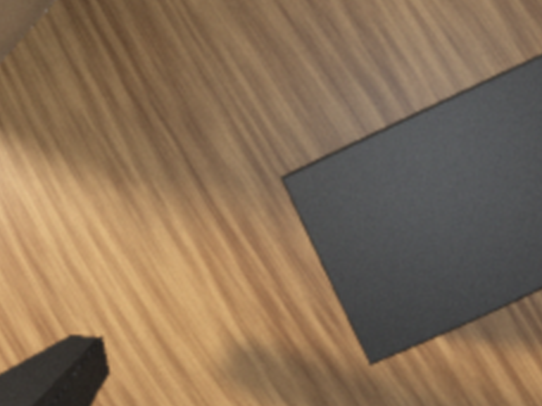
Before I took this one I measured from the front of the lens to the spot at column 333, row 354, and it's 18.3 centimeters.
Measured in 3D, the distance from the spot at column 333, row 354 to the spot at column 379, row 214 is 6 centimeters.
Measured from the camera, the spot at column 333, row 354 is 18.3 centimeters away.
